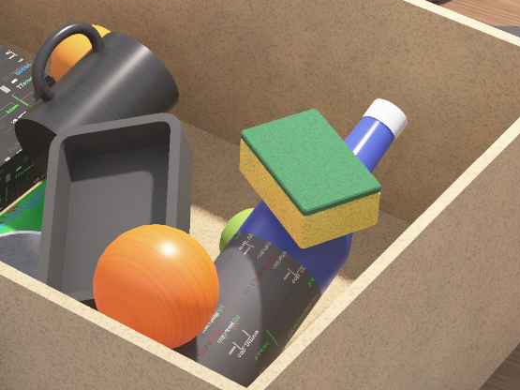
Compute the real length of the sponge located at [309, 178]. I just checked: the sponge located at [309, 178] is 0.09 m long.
0.09 m end to end.

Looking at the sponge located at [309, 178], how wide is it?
0.06 m

